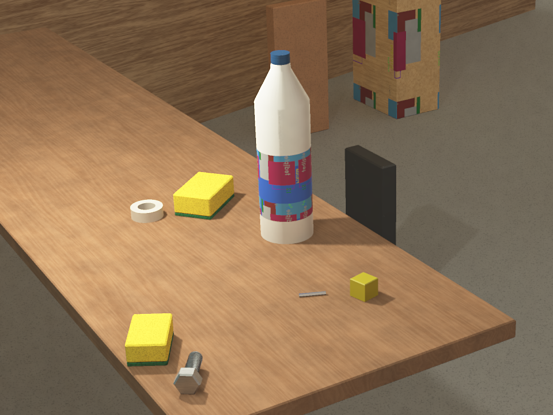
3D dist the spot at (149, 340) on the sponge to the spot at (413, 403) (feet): 5
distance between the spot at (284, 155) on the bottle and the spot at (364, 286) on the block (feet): 1
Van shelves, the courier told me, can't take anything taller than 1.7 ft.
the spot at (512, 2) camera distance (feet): 21
